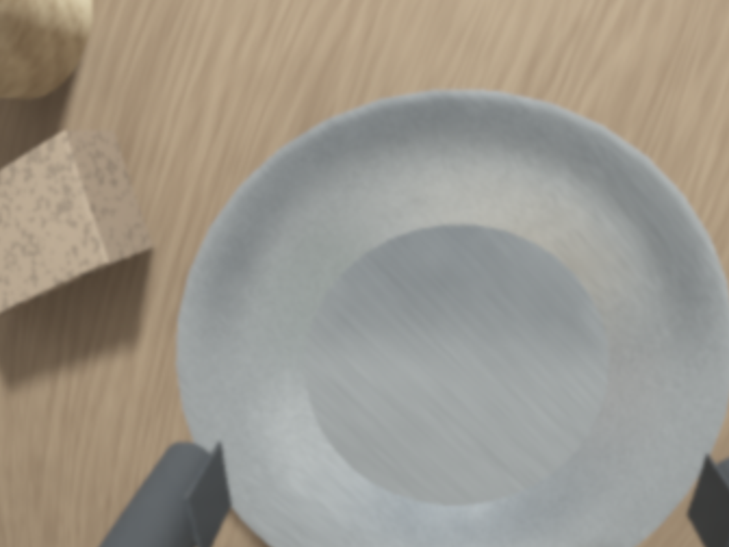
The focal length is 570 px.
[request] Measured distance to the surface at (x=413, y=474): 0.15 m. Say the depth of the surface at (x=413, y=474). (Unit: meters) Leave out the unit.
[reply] 0.15
